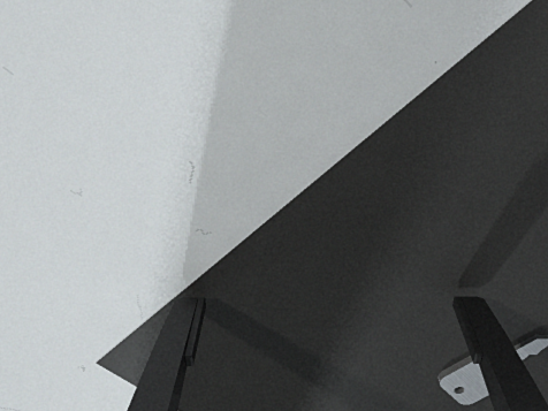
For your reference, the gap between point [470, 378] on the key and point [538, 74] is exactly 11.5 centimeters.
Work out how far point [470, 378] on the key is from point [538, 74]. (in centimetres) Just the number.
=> 11.5
